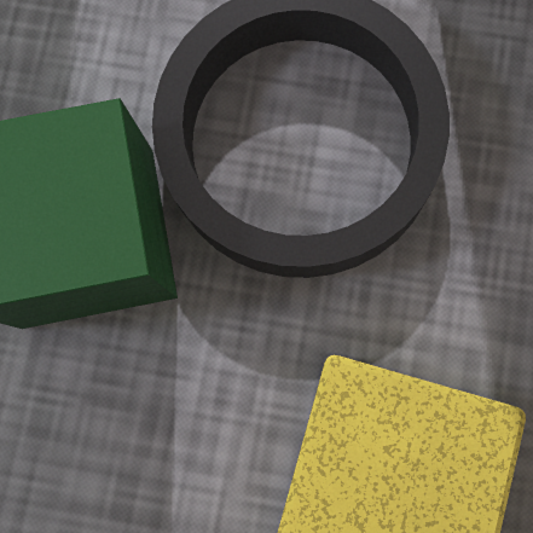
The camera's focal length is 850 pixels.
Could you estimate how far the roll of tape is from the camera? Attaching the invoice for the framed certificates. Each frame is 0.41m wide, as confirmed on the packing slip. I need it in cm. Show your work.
Physical size ≈ 9.6 cm
Endpoints: (197, 231), (405, 23)
Apparent size = sqrt((405 - 197)^2 + (231 - 23)^2) = 294 px
Depth = focal length * physical size / apparent size = 850 * 9.6 / 294 = 27.8 cm
